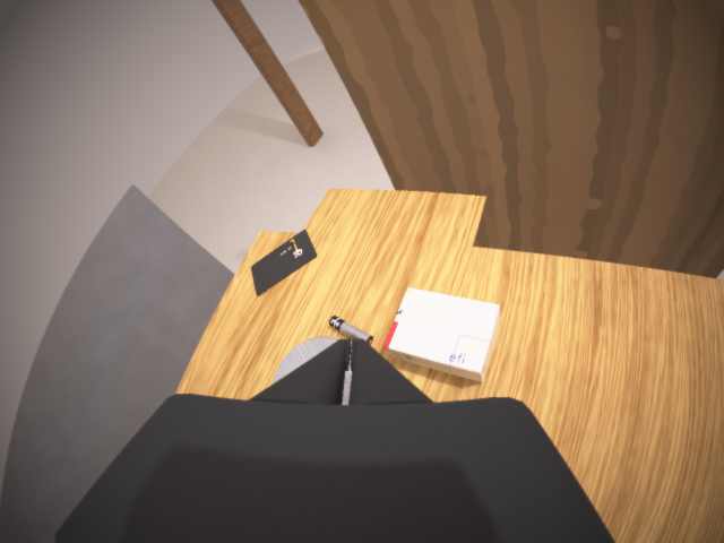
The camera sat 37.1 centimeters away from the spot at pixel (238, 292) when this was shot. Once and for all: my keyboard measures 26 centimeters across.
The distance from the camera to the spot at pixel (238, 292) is 37.1 centimeters.
